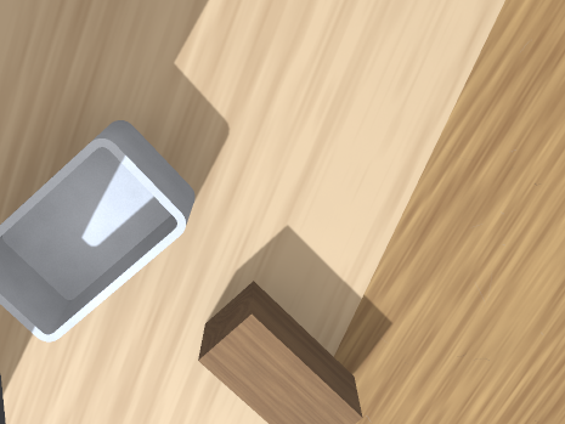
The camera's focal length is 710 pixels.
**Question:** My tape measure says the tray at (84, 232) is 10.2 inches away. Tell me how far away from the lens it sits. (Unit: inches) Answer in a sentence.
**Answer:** No need to estimate: it's 10.2 inches.

